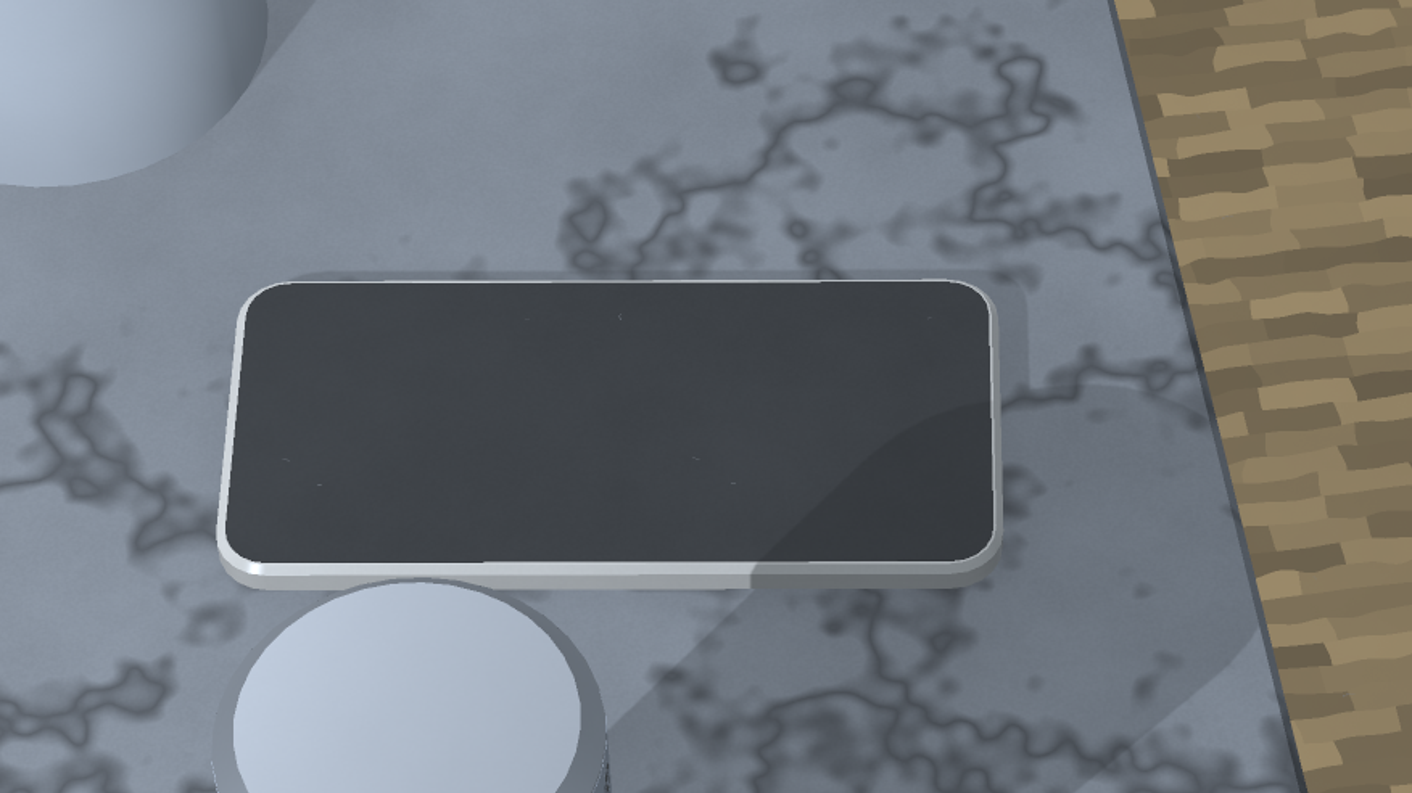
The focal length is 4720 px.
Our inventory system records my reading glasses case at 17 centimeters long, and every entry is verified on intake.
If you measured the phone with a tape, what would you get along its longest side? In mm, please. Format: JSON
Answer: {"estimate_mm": 159}
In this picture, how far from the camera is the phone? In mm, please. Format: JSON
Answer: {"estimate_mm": 966}
